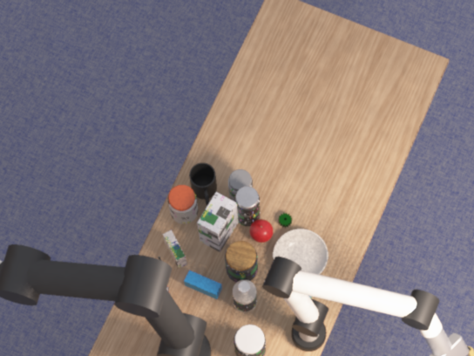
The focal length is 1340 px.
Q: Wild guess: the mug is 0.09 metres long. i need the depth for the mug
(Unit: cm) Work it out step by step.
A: Real span ≈ 11.6 cm
Opposite edges: (200, 163), (207, 204)
Span in pixels = √((207 − 200)² + (204 − 163)²) = 42 px
Depth = focal length × real span ÷ span in pixels = 1340 × 11.6 ÷ 42 = 370.1 cm
